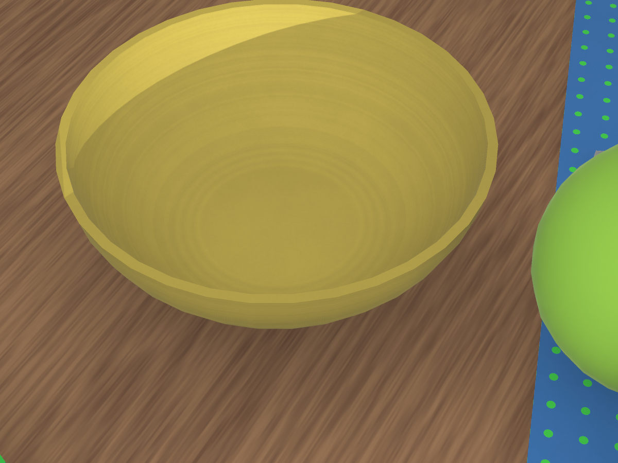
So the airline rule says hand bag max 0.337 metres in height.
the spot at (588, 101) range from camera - 0.4 metres.
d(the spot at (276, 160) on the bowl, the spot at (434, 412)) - 0.109 metres.
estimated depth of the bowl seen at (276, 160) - 0.375 metres.
